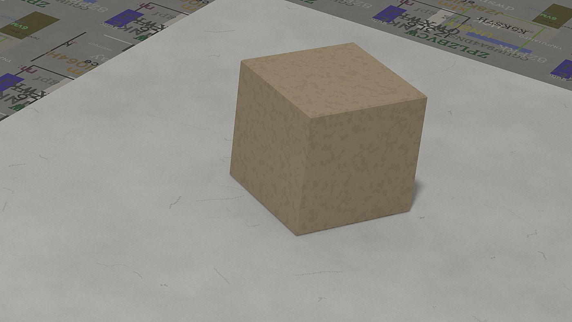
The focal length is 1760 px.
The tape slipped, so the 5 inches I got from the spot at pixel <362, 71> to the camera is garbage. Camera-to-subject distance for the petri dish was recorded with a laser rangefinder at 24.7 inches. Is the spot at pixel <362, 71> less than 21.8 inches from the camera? no
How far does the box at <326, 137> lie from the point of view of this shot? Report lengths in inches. Close to 31.6 inches.
